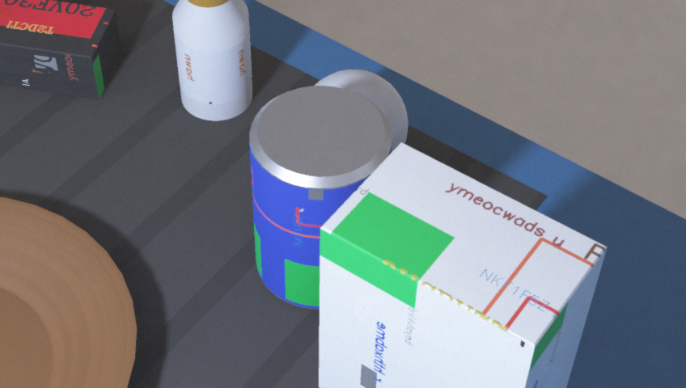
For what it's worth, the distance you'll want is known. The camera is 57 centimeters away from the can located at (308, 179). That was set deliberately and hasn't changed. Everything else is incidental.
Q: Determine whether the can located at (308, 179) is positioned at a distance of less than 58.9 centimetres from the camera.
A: yes
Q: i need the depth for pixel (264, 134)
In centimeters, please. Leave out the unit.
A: 58.7
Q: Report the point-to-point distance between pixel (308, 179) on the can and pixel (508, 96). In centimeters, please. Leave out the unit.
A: 140.8
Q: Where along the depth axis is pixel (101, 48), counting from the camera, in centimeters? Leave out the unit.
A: 73.8
